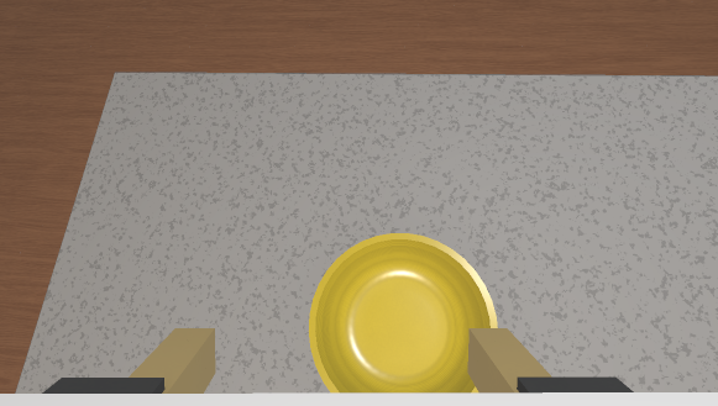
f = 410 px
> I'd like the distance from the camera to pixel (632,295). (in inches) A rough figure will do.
I'd estimate 8 inches.
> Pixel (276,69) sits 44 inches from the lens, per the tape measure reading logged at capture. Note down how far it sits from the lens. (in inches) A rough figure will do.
The answer is 44 inches.
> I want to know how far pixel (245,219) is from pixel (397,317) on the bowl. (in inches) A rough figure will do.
It comes to 4 inches.
